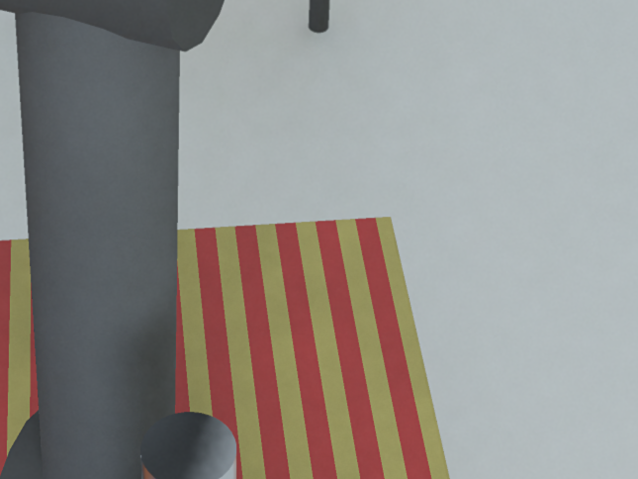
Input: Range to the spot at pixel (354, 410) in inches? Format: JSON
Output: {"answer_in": 36}
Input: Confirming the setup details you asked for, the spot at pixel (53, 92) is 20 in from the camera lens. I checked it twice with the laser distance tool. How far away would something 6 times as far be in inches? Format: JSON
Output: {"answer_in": 120}
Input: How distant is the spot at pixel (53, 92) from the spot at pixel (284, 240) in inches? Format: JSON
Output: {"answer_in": 20}
